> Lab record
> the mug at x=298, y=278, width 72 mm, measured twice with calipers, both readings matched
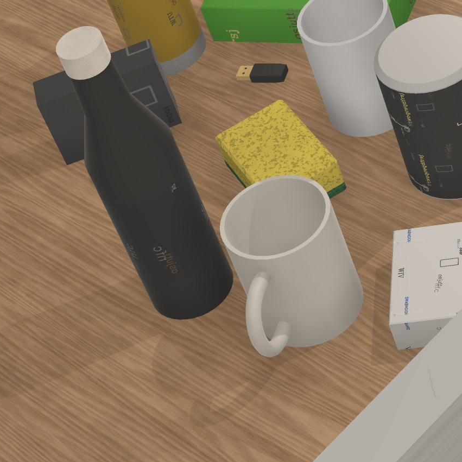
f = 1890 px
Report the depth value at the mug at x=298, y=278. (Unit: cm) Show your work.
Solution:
True size ≈ 7.2 cm, as given
Edges: (238, 276), (346, 246)
Size in the image = √((346 − 238)² + (276 − 246)²) = 112 px
Depth = focal length × true size ÷ size in the image = 1890 × 7.2 ÷ 112 = 121.5 cm
